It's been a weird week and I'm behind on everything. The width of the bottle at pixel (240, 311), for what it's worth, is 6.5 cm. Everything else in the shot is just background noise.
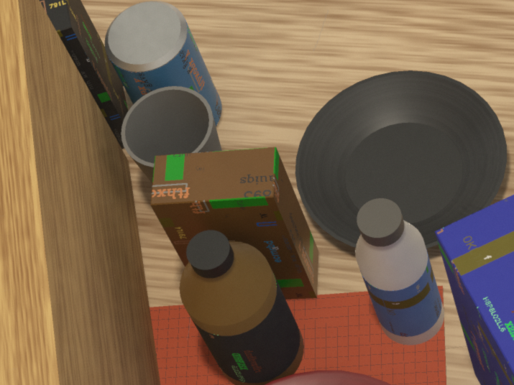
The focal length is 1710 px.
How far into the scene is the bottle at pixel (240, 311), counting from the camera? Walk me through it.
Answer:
Actual size ~ 6.5 cm (from the question)
Edges: (196, 327), (280, 287)
Apparent size = sqrt((280 - 196)**2 + (327 - 287)**2) = 93 px
Depth = focal length * actual size / apparent size = 1710 * 6.5 / 93 = 119.5 cm
